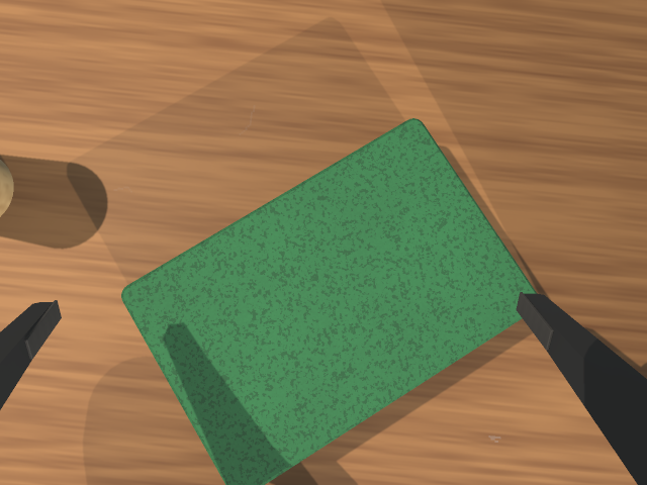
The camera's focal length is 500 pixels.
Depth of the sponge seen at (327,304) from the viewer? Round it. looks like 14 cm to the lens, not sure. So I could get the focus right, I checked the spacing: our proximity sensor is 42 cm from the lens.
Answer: 16 cm
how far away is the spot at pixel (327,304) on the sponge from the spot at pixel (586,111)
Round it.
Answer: 13 cm
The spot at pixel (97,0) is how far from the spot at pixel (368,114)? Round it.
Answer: 11 cm
